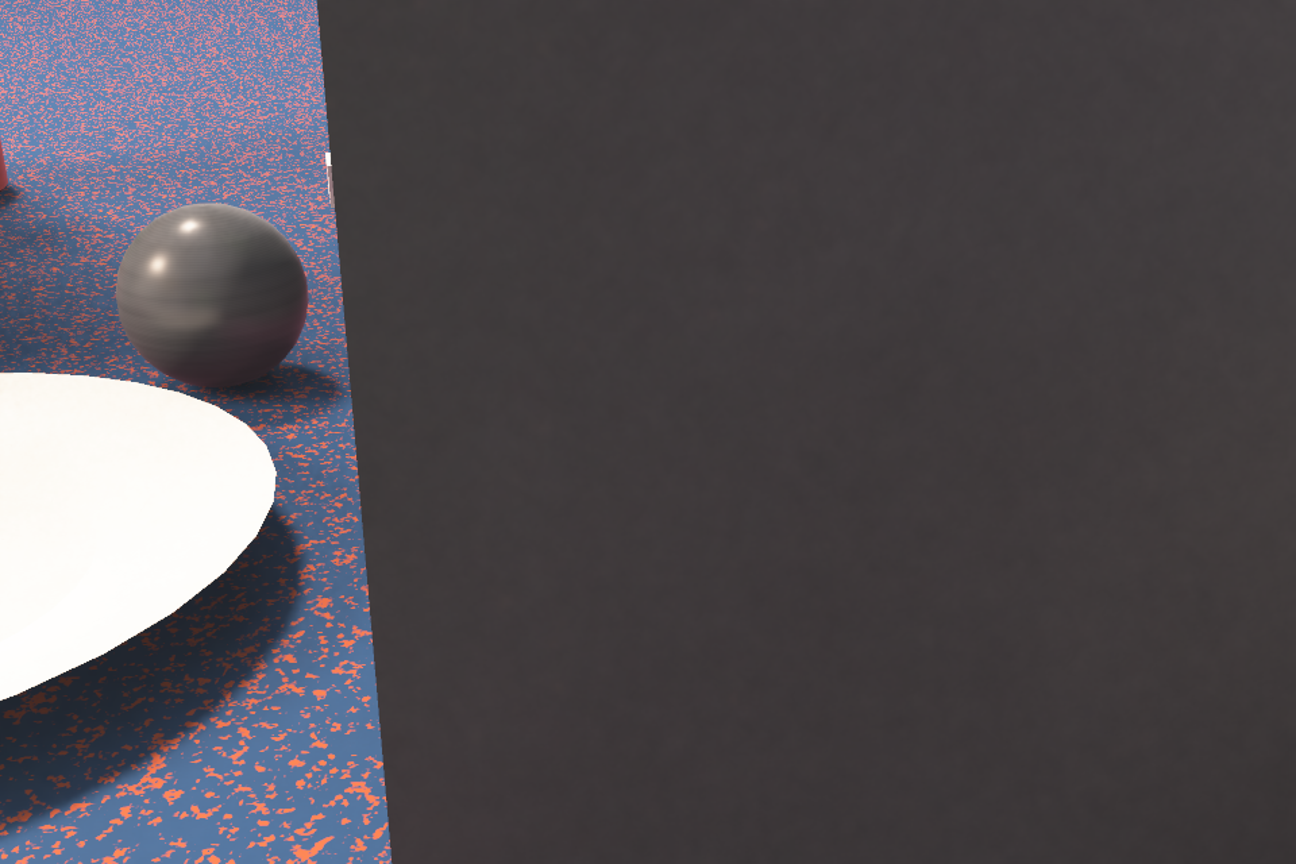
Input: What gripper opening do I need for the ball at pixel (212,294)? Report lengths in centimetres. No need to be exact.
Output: 5
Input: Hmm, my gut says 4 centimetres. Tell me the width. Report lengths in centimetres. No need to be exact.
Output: 5
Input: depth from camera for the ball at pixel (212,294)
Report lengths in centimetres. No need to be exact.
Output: 34
